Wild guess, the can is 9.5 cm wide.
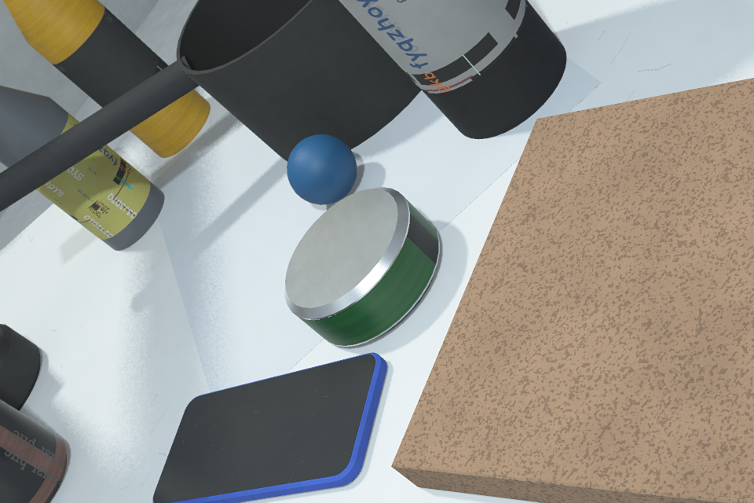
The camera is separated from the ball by 66.4 cm.
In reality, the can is 8.2 cm wide.
